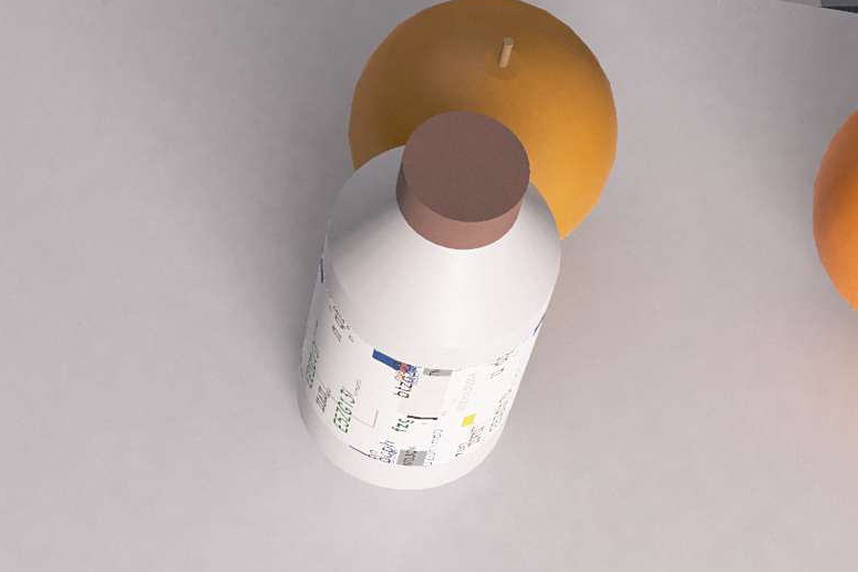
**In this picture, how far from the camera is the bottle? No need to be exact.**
27 inches

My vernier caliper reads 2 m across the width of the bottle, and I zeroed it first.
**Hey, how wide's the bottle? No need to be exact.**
About 2 inches, going by the photo. Is 2 m a typo?

